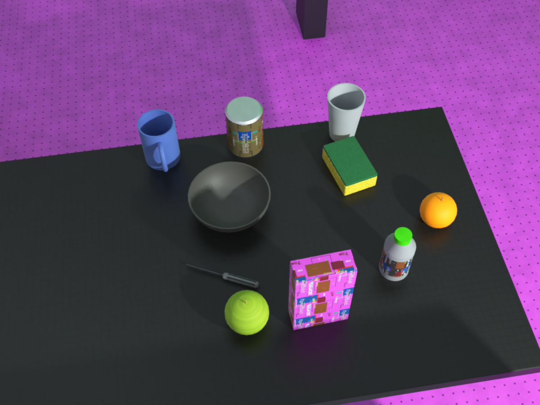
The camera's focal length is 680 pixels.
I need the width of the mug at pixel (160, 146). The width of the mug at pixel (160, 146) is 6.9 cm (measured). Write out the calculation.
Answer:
Real span = 6.9 cm (given)
There's nothing to calculate: the width is 6.9 cm.
